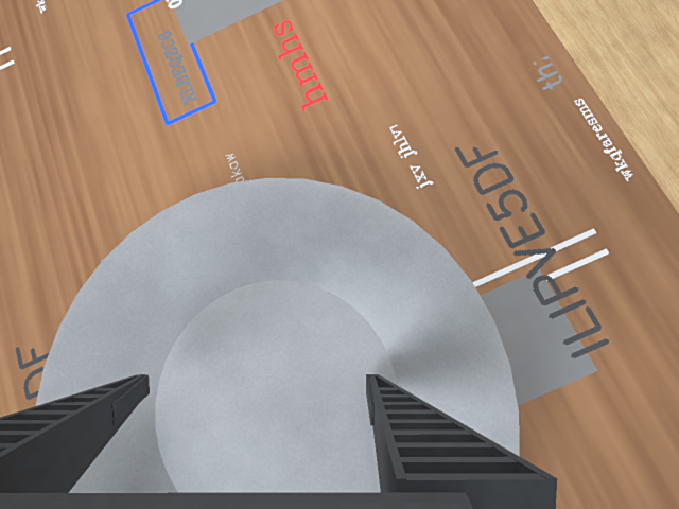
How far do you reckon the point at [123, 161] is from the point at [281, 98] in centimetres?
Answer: 7.1 cm
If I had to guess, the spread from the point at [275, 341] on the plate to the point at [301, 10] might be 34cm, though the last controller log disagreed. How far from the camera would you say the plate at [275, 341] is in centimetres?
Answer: Roughly 14.8 cm.
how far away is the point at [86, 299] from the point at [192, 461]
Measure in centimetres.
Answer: Just about 6.6 cm.
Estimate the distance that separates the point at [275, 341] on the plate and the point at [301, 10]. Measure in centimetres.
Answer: Straight line: 13.9 cm.
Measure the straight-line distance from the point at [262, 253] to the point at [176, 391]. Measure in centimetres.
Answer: Looks like 5.7 cm.
